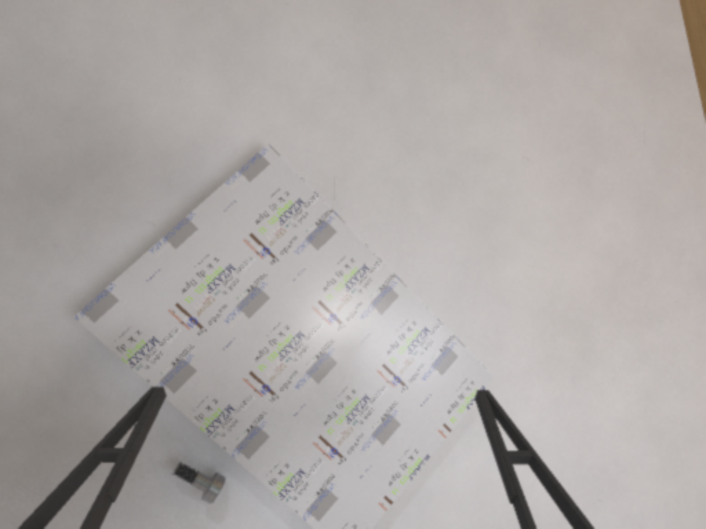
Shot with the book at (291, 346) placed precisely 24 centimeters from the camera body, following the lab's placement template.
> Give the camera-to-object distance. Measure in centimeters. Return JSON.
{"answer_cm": 24}
